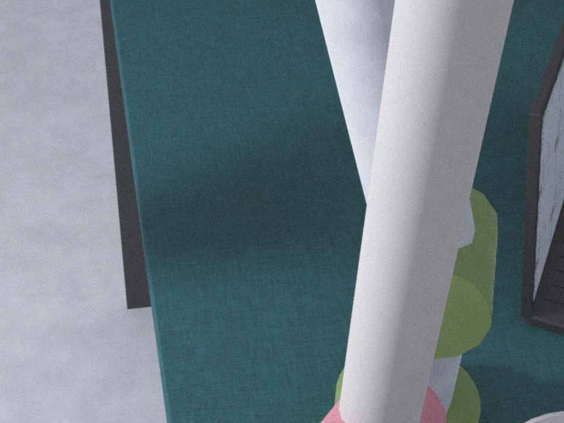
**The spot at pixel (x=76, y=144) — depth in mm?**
2117

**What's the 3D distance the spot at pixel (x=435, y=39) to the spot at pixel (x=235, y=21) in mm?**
842

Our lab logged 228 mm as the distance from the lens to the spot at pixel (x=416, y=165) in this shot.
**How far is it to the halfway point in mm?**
114

